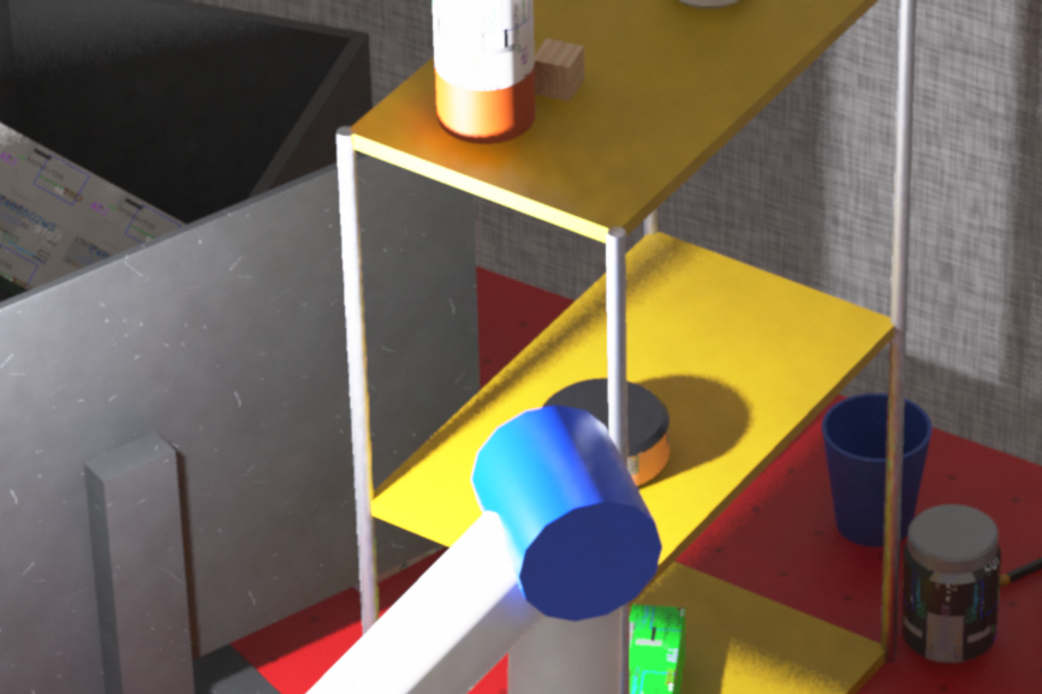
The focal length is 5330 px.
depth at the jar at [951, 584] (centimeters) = 371
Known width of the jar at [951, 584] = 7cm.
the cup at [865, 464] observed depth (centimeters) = 396
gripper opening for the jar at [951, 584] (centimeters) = 7
